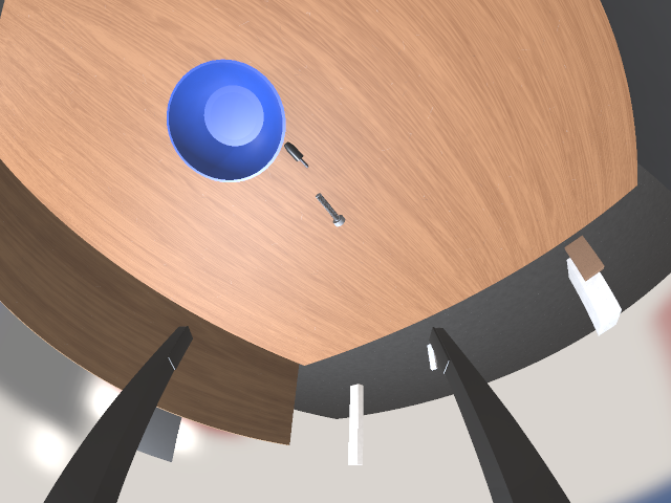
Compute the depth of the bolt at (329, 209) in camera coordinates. About 320 millimetres.
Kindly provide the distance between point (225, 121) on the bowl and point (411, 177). About 225 millimetres.
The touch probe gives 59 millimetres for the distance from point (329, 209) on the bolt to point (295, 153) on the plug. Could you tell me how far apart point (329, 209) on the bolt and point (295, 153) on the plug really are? 59 millimetres.
